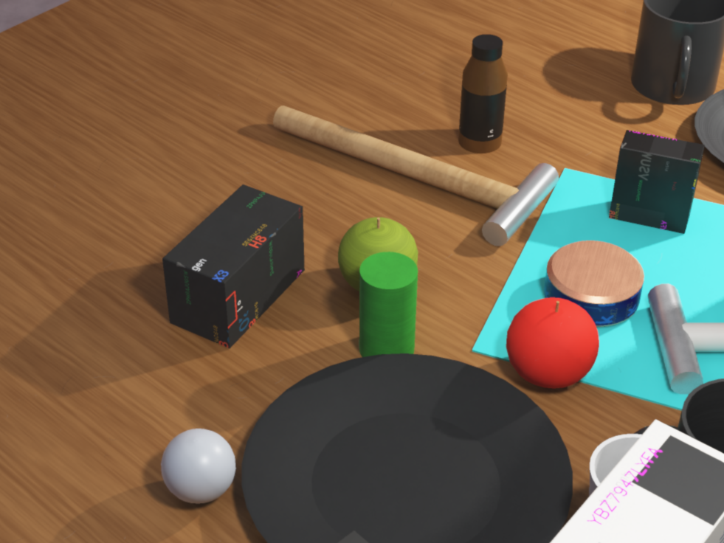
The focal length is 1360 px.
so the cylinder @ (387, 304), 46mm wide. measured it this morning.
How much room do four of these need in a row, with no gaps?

184mm

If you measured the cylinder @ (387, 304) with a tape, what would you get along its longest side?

86mm

